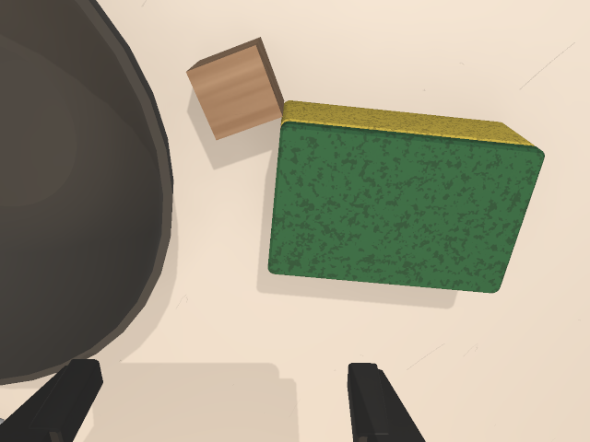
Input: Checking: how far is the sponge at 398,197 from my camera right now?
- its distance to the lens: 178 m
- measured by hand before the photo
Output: I think there's been a mix-up: it looks like 178 millimeters, not 178 m.
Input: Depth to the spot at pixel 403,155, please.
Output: 171 millimeters
